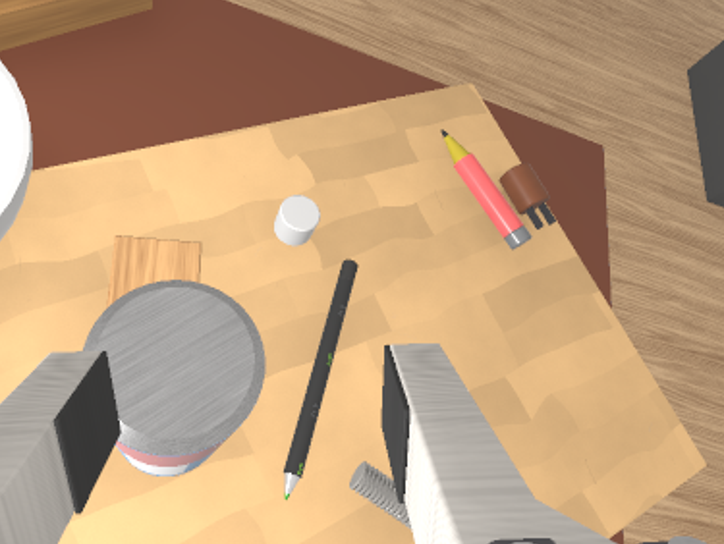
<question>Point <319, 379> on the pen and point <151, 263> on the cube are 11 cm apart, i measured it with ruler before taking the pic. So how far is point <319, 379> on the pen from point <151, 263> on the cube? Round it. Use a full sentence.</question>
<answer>A straight line from point <319, 379> on the pen to point <151, 263> on the cube would be 11 cm long.</answer>
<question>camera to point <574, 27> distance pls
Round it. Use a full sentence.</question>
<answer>Point <574, 27> has a depth from the camera of 184 cm.</answer>
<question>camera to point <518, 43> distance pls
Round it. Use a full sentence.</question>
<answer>The camera is separated from point <518, 43> by 171 cm.</answer>
